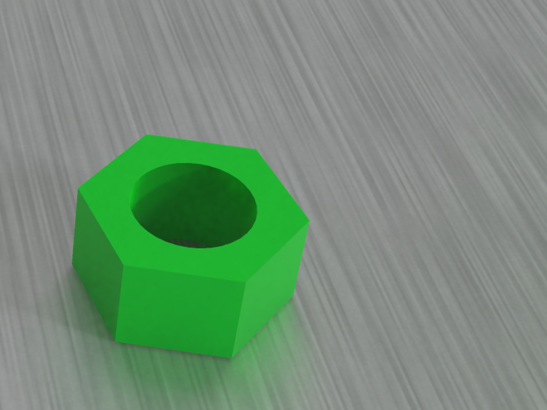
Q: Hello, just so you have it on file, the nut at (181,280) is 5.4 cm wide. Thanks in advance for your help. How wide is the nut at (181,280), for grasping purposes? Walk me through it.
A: Actual size = 5.4 cm (given)
So the width is 5.4 cm.
